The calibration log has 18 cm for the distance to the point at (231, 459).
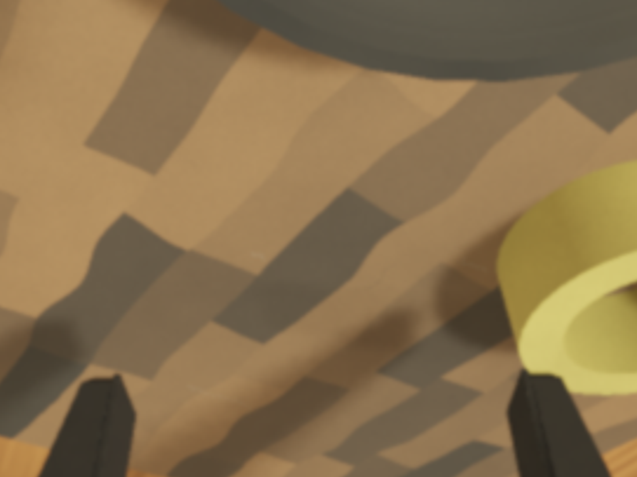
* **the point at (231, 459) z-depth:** 18 cm.
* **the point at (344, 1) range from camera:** 7.3 cm.
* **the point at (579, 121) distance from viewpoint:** 10.6 cm.
